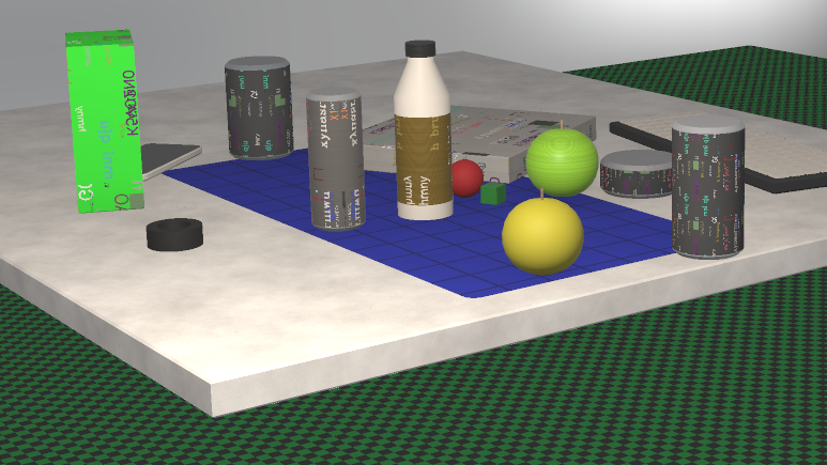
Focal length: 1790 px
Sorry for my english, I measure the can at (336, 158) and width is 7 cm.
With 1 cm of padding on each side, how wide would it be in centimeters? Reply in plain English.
That would be 9 cm.
